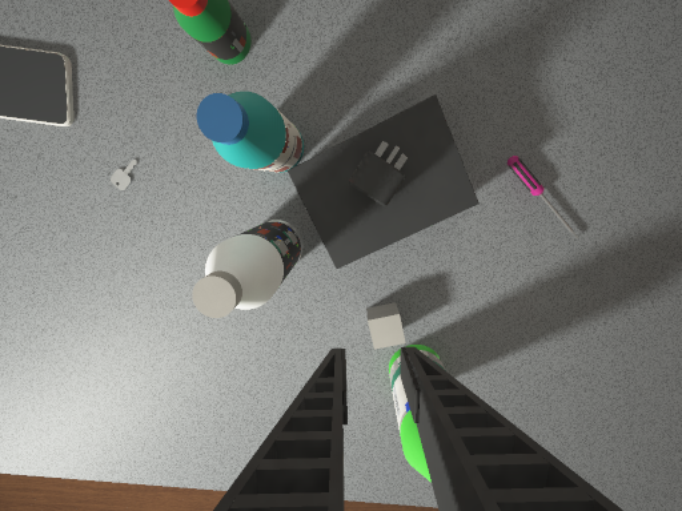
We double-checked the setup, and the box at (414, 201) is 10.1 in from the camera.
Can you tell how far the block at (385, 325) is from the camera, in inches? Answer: 11.6
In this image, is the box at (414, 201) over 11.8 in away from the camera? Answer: no
